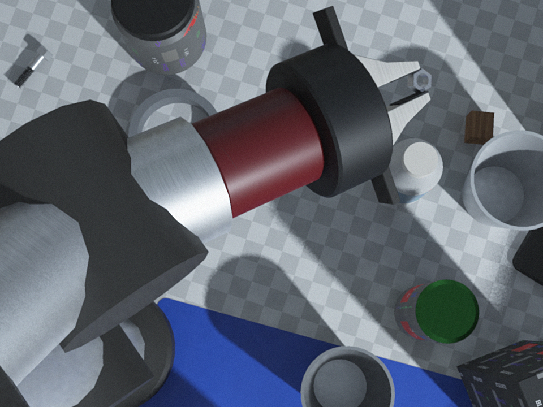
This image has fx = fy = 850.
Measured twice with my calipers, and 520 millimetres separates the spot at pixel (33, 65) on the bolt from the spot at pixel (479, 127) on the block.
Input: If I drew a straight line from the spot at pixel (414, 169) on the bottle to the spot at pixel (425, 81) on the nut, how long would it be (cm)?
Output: 25.9
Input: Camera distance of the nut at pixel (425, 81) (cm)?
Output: 61
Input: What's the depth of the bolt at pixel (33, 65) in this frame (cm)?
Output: 99.7
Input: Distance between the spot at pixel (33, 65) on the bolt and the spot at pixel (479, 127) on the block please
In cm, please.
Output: 52
